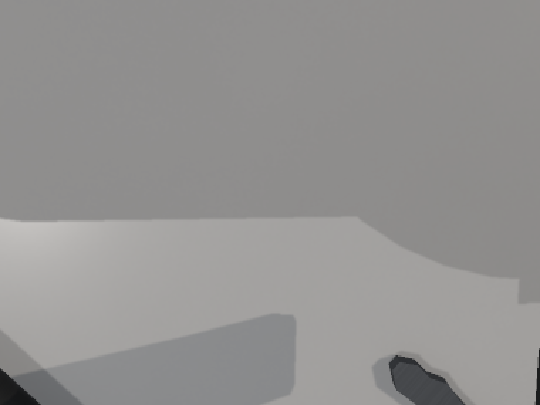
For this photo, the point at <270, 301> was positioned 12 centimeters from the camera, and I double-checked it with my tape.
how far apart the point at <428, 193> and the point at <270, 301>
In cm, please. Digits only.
3
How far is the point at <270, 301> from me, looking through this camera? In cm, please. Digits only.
12
